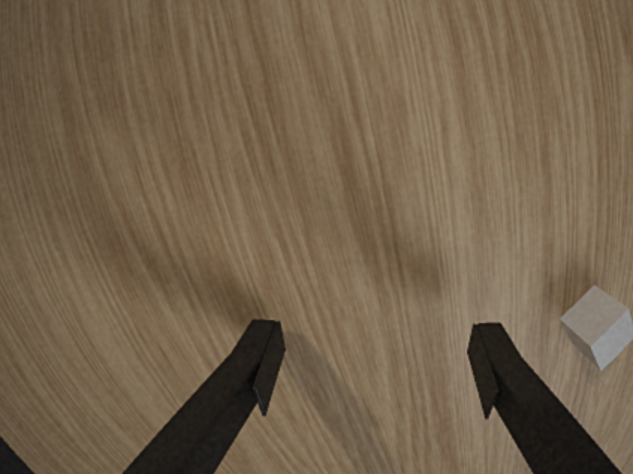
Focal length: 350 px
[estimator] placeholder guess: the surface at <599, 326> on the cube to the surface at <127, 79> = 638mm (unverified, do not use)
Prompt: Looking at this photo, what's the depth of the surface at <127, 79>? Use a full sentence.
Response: Along the camera's viewing axis, the surface at <127, 79> is 92mm out.

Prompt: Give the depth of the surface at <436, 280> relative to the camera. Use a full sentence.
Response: The range from the camera to the surface at <436, 280> is 116mm.

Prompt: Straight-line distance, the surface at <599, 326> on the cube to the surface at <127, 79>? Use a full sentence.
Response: A straight line from the surface at <599, 326> on the cube to the surface at <127, 79> would be 196mm long.

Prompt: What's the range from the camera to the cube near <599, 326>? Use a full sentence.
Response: Relative to the camera, the cube near <599, 326> sits at a depth of 105mm.

